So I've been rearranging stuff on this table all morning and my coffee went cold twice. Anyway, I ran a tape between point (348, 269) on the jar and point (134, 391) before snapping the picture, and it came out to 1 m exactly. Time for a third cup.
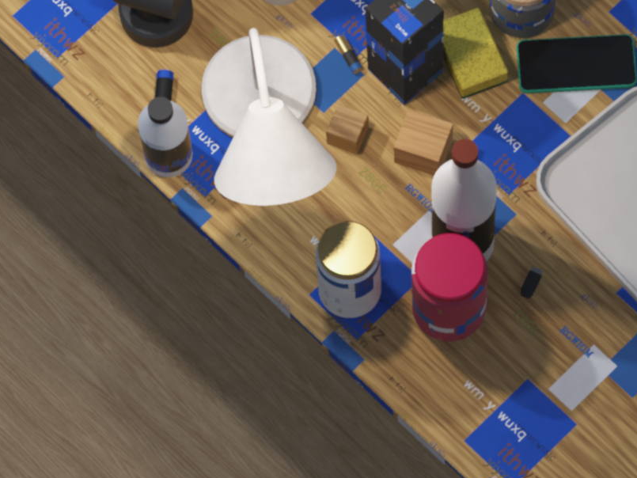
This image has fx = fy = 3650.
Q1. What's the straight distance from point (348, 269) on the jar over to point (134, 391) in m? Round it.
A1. 1 m.

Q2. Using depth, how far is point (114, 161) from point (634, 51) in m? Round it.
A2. 1.1 m.

